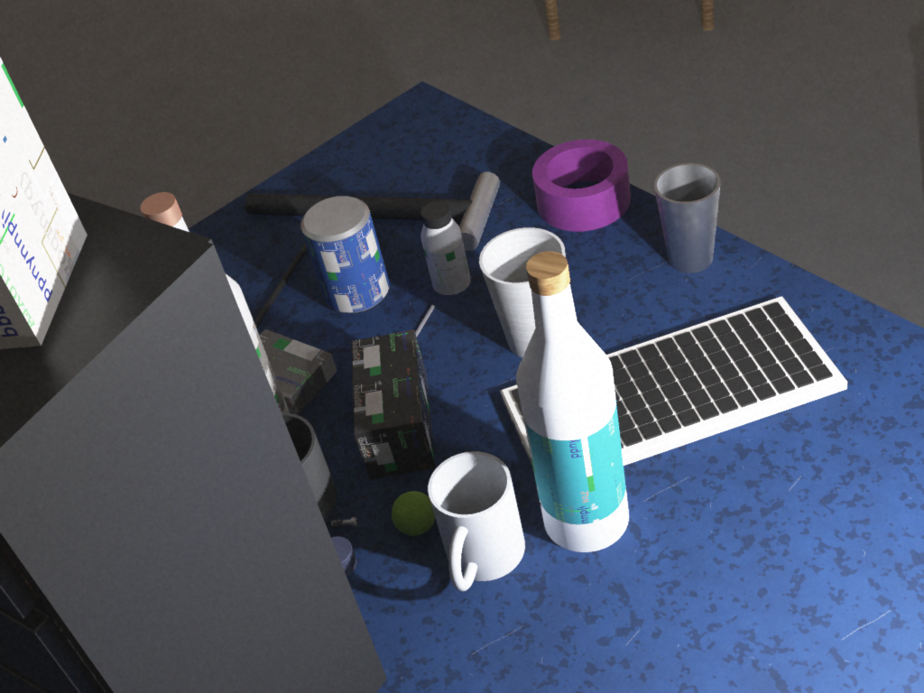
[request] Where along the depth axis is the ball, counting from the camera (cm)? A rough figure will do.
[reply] 109
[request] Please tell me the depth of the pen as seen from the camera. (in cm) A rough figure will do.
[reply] 139
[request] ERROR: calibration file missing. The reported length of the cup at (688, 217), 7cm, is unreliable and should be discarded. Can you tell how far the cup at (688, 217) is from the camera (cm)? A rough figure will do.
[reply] 124
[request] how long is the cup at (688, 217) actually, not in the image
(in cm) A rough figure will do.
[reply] 11
